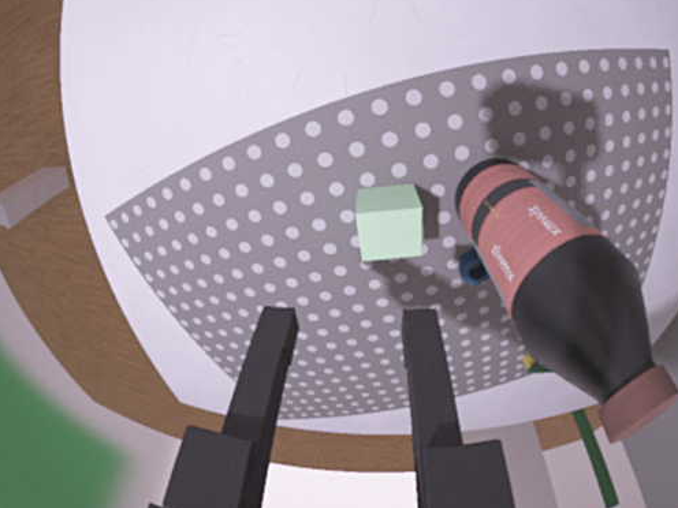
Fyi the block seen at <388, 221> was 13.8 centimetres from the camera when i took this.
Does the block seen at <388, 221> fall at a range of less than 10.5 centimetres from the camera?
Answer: No
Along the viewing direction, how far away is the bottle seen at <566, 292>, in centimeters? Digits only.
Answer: 6.7
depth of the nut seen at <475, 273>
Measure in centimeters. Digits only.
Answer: 18.6
